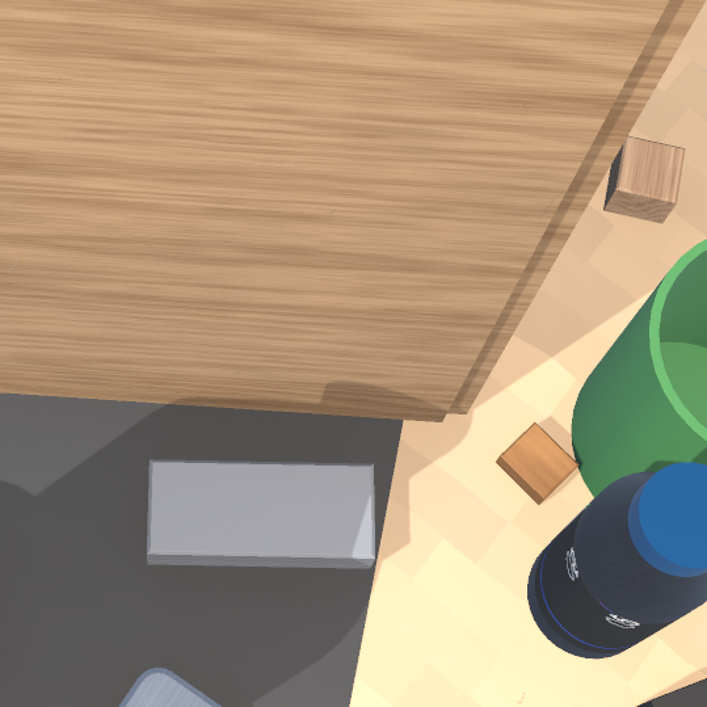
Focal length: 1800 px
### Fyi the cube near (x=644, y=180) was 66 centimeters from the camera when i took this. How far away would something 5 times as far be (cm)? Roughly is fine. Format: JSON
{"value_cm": 330}

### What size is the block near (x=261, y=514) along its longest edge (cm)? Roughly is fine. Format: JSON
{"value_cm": 8}

